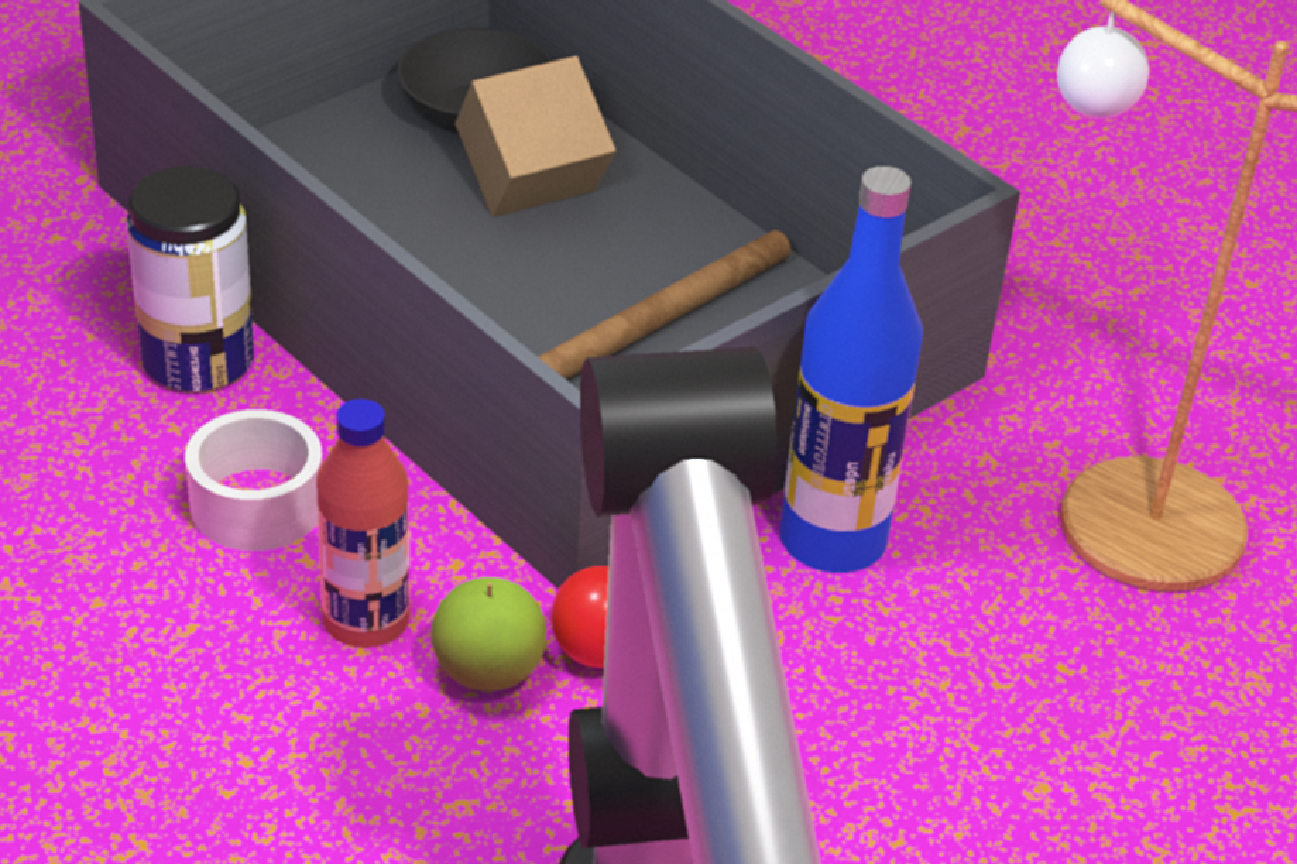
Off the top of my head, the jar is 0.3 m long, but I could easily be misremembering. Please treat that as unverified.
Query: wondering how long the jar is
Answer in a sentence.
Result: I'd say 0.16 m.
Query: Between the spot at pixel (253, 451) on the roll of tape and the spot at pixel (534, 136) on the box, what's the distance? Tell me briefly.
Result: approx 0.37 m
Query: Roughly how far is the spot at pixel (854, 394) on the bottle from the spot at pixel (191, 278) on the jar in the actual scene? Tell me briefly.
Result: 0.48 m
